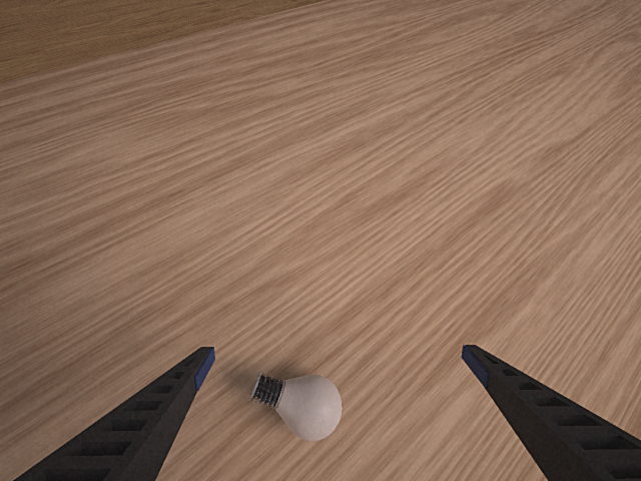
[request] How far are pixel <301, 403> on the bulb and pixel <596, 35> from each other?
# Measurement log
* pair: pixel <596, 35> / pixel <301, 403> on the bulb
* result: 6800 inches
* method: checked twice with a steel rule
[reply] Roughly 26.9 inches. The 6800 inches figure must have the wrong number or unit.
